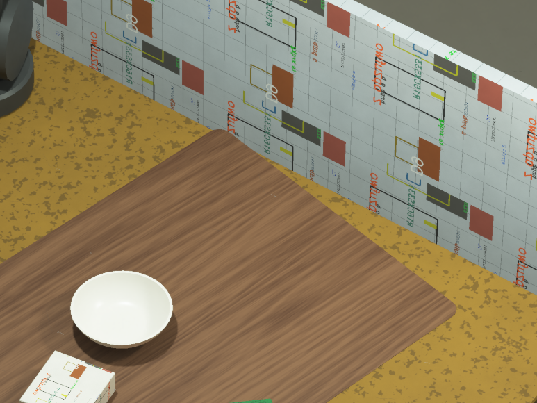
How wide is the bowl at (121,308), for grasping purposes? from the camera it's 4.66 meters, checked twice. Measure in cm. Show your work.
Distance ≈ 466.0 cm (from the question)
Edges: (71, 309), (171, 309)
Size in the image = 171 − 71 = 100 px
Focal length ≈ 4120 px
Actual size = distance × size in the image ÷ focal length = 466.0 × 100 ÷ 4120 = 11.3 cm
